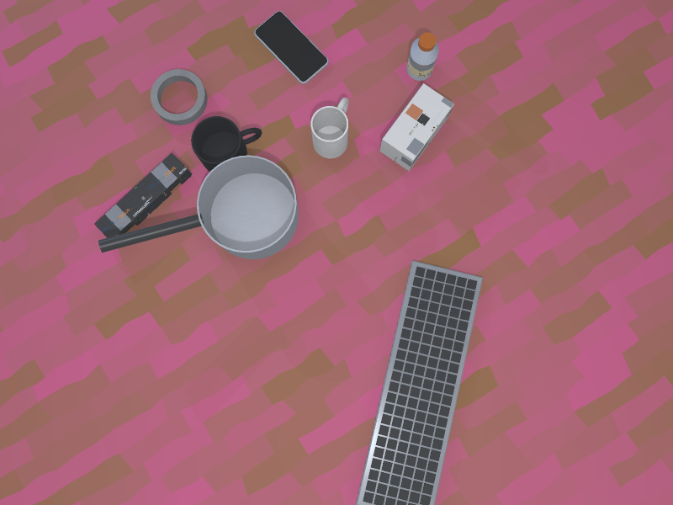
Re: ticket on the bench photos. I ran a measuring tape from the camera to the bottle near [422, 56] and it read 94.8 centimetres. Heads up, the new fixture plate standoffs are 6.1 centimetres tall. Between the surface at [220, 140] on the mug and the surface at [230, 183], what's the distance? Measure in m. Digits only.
0.072
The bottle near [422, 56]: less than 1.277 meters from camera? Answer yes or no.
yes
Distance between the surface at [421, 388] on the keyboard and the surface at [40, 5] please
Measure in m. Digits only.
0.871
